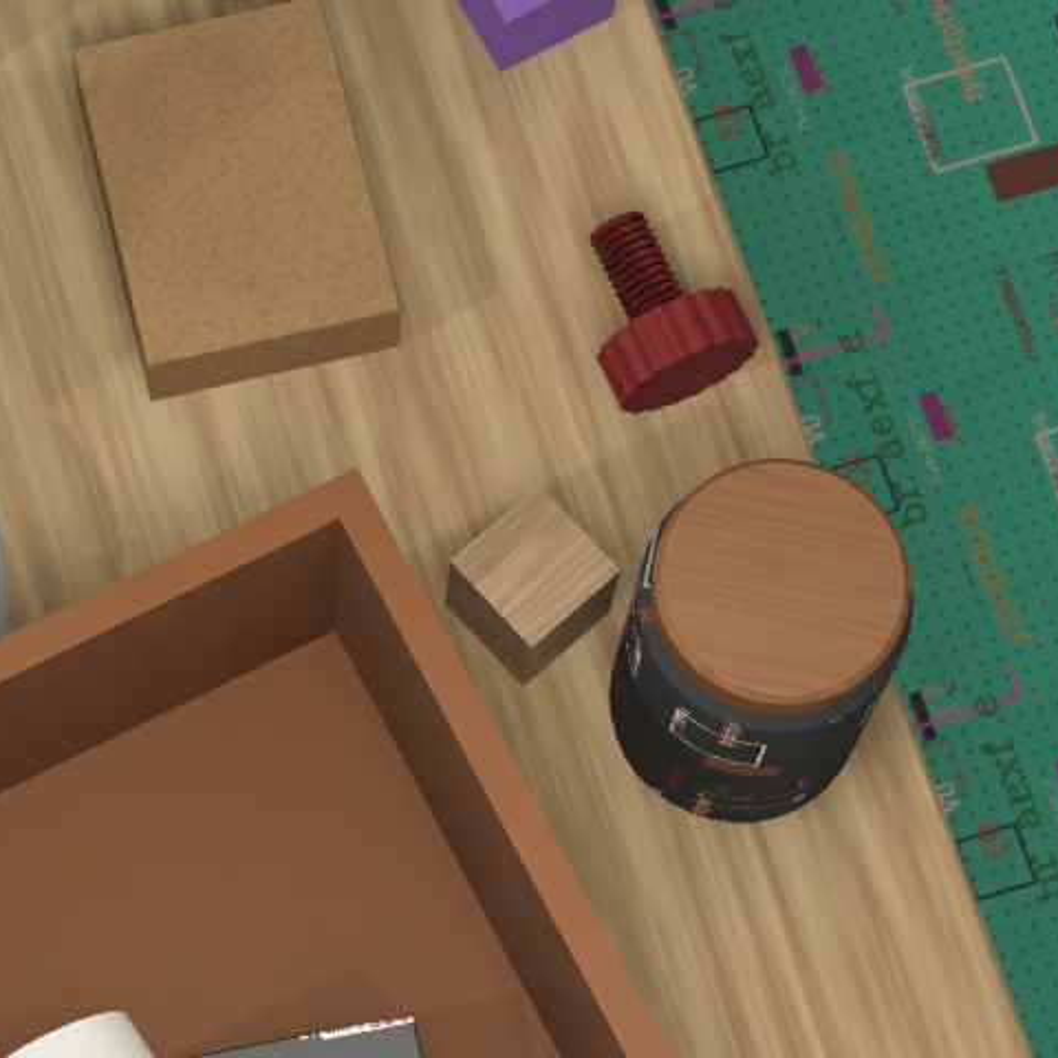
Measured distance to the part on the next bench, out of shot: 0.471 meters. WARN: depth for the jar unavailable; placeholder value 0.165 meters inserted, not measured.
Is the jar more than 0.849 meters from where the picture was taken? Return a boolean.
True
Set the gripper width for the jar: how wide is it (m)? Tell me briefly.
0.075 meters or so.
